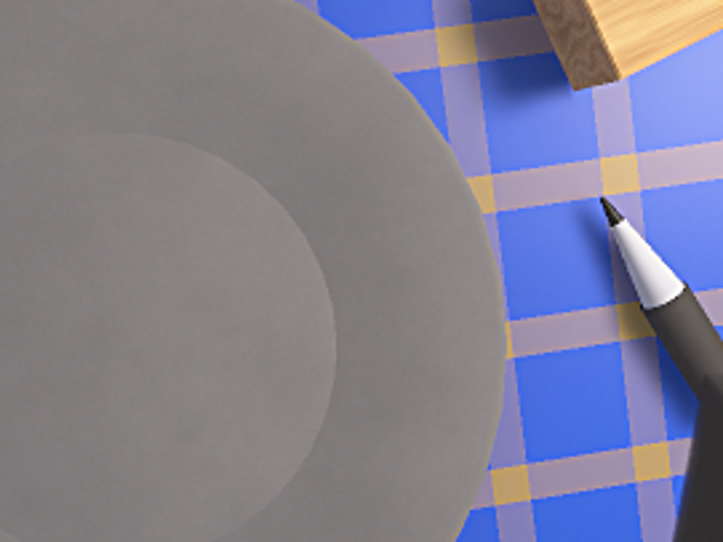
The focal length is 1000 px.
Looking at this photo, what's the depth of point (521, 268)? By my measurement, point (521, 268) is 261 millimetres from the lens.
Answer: 261 millimetres
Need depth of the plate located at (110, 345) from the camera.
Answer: 243 millimetres
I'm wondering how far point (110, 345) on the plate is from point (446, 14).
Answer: 117 millimetres
